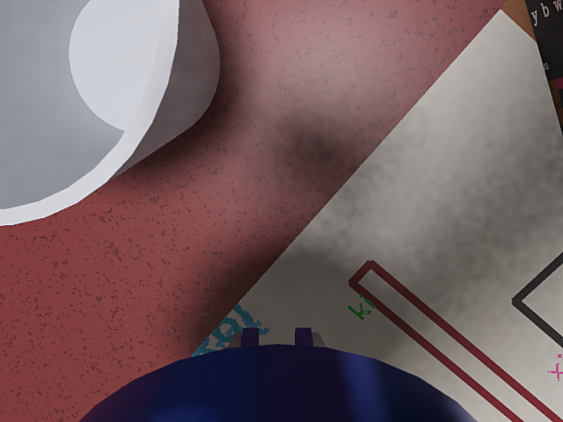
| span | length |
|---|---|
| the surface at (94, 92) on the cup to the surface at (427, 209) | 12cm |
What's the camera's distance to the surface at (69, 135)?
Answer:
about 12cm
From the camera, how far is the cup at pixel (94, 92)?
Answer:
about 14cm
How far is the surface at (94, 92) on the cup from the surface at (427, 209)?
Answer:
12cm
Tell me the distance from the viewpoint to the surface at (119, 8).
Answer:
about 14cm
